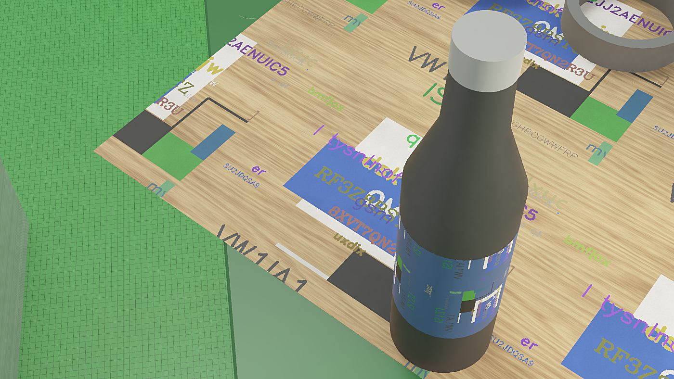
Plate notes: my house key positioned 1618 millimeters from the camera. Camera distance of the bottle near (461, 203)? 425 millimeters
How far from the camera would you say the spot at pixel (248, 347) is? 552 millimeters
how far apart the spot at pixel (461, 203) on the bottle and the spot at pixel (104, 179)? 1054 millimeters
